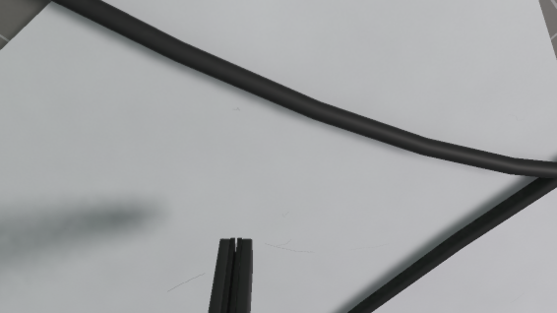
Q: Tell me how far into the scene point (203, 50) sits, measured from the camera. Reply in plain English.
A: It's roughly 108 millimetres from the lens.
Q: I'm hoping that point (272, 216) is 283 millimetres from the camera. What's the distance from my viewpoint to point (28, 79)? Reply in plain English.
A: Maybe 111 millimetres.
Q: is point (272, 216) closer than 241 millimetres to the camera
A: Yes
